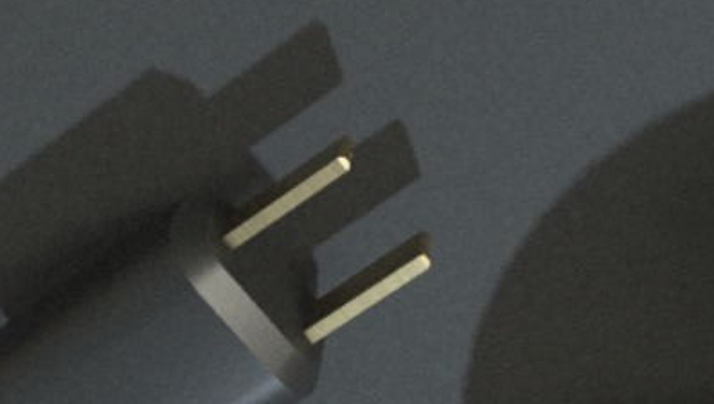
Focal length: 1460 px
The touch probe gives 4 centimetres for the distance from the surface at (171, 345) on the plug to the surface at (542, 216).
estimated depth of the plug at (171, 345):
14 centimetres
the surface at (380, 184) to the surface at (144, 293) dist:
3 centimetres
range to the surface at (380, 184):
15 centimetres
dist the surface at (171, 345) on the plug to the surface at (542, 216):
4 centimetres
